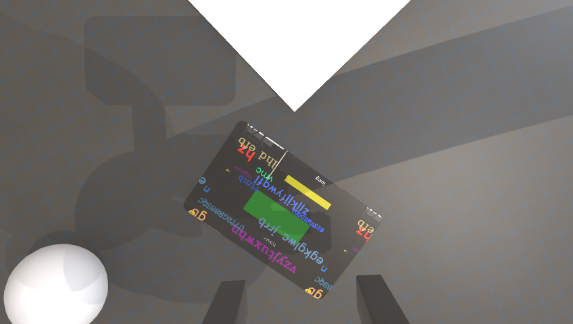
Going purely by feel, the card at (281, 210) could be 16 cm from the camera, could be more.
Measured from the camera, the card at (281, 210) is 20.7 cm away.
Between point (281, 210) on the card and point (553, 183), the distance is 13.2 cm.
